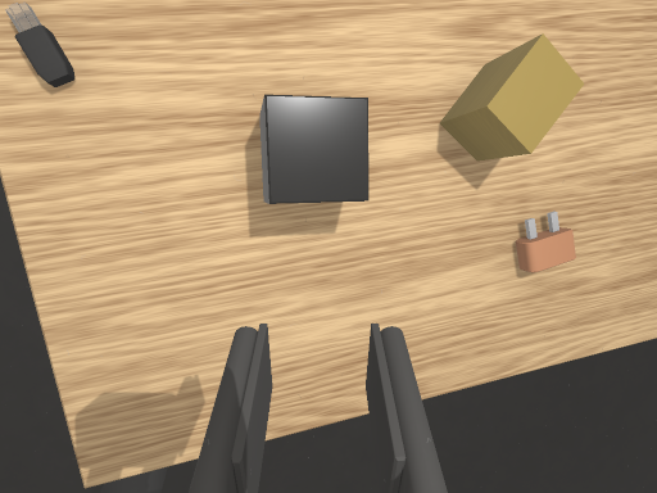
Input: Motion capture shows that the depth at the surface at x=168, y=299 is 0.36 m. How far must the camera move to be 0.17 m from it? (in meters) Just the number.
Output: 0.19
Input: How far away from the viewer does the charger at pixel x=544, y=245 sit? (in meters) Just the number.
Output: 0.414
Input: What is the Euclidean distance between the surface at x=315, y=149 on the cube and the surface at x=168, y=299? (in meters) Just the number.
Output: 0.201
